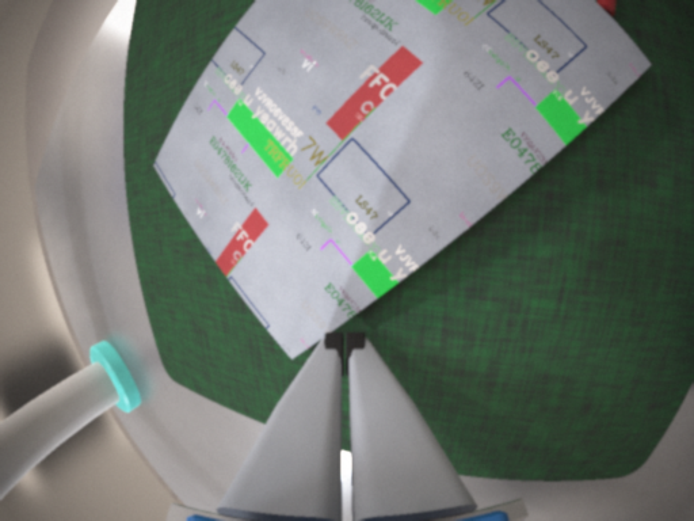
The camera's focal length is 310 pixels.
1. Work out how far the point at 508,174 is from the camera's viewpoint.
Relative to the camera, the point at 508,174 sits at a depth of 84mm.
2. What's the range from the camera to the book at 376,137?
The depth of the book at 376,137 is 97mm.
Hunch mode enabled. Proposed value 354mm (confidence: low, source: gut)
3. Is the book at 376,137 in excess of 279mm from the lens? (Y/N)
N
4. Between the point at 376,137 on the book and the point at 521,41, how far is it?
The straight-line distance between the point at 376,137 on the book and the point at 521,41 is 61mm.
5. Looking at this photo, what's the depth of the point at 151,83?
Relative to the camera, the point at 151,83 sits at a depth of 146mm.
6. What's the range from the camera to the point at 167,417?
The camera is separated from the point at 167,417 by 254mm.
